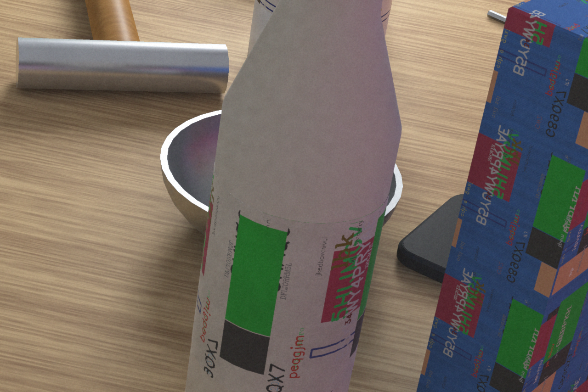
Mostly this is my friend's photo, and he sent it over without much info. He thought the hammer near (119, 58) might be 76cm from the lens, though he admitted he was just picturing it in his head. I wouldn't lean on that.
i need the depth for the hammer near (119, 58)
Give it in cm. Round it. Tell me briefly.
The hammer near (119, 58) sits about 74cm away.
